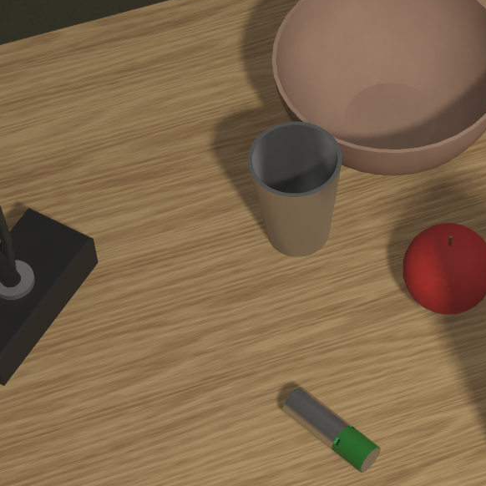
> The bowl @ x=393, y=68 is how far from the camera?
1.48 m.
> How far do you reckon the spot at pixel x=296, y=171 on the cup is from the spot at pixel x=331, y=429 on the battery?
0.2 m.
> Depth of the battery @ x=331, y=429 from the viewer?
1.28 m.
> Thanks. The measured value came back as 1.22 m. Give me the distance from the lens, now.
1.22 m.
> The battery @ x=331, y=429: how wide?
0.02 m.
